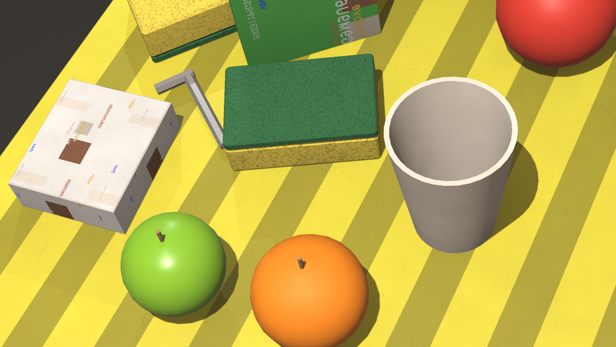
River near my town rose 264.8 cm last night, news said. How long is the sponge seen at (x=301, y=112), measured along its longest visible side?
9.8 cm.
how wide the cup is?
6.8 cm.
